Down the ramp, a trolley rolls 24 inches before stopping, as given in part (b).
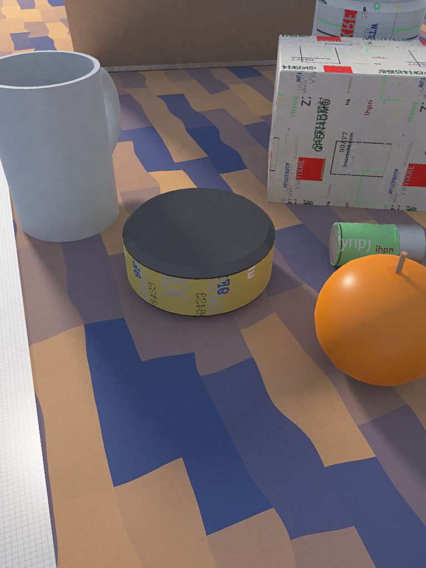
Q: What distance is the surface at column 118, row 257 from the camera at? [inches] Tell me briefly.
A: The depth is 11.8 inches.
